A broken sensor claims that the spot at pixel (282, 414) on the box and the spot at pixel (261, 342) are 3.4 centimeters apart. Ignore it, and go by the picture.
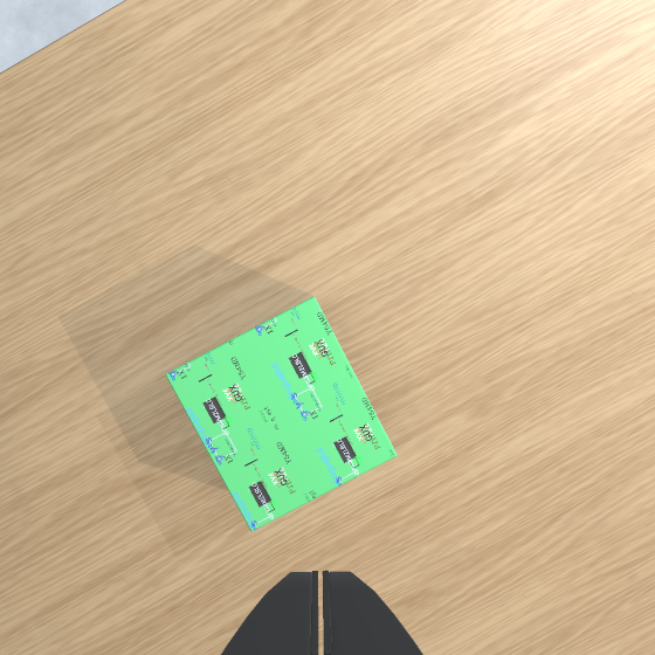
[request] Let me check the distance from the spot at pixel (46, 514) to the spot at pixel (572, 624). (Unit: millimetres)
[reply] 363 millimeters.
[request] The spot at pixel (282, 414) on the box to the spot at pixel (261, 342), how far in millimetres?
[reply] 43 millimeters.
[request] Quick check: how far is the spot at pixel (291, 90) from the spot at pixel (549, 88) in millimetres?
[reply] 166 millimeters.
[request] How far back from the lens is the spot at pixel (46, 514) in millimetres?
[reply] 377 millimeters.
